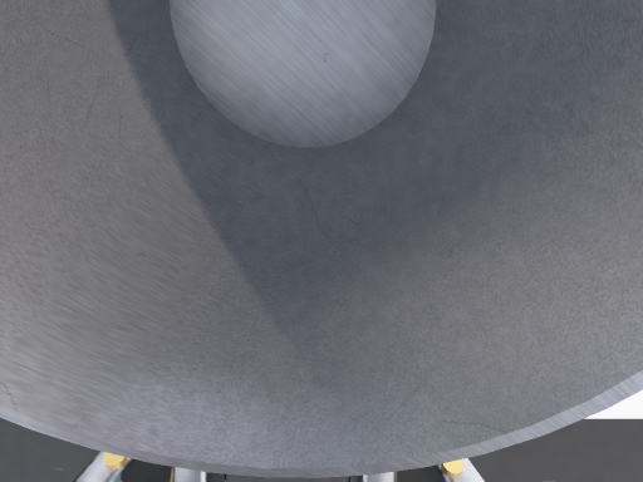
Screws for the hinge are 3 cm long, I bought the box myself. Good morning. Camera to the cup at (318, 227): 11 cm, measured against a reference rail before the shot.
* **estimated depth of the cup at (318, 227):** 11 cm
